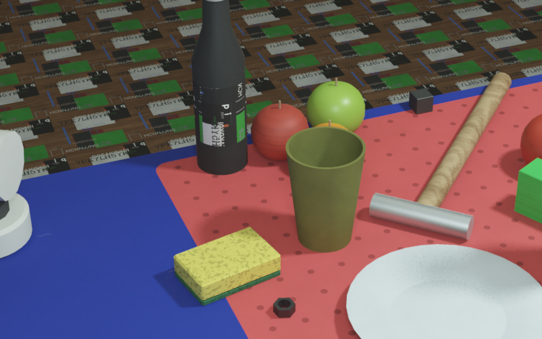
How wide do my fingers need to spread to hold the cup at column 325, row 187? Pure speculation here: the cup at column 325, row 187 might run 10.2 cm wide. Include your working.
Depth: about 124.3 cm
Opposite edges: (290, 183), (358, 194)
Span in pixels = sqrt((358 - 290)^2 + (194 - 183)^2) = 69 px
Focal length: about 1210 px
Real span = depth * span in pixels / focal length = 124.3 * 69 / 1210 = 7.1 cm
